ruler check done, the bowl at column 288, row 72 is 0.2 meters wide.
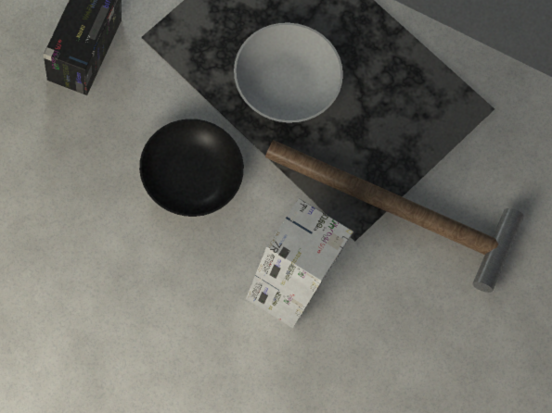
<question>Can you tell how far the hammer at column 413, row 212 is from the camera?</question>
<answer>That's 2.03 meters.</answer>
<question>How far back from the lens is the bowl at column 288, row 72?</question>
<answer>That's 2.12 meters.</answer>
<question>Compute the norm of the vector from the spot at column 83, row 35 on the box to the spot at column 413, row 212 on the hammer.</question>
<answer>0.67 meters</answer>
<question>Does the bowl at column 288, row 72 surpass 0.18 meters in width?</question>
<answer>Yes</answer>
